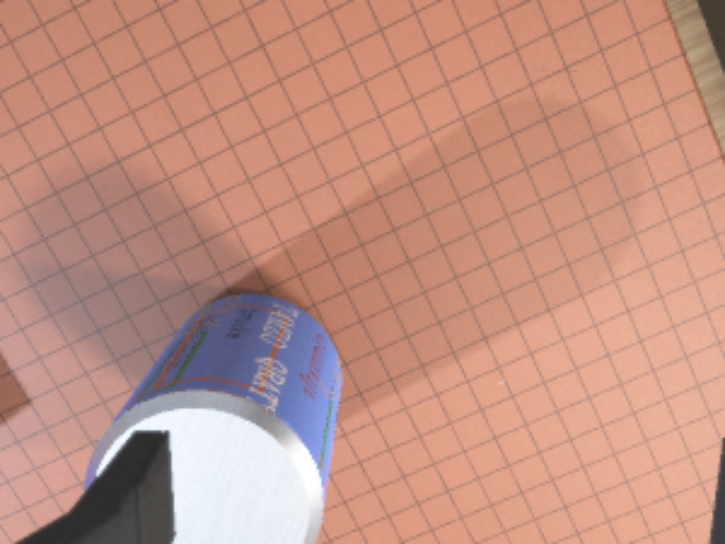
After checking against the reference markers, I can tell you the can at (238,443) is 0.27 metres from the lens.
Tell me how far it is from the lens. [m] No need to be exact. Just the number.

0.27

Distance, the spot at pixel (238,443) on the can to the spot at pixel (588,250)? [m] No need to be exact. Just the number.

0.18

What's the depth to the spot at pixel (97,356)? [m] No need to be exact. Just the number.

0.39

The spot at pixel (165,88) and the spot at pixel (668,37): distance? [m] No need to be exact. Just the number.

0.2

